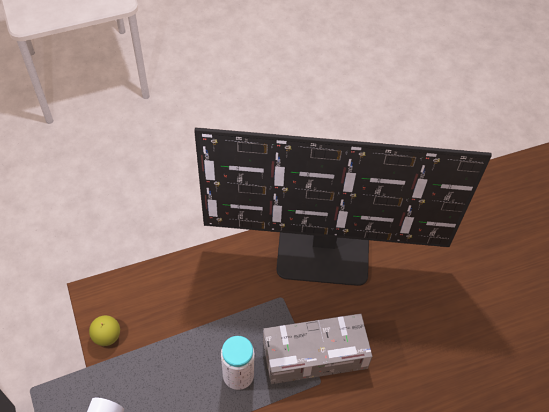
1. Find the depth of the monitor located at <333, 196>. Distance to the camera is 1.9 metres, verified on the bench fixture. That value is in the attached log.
1.9 metres
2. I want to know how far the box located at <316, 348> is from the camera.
1.9 metres
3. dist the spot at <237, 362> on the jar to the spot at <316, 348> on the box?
0.23 metres
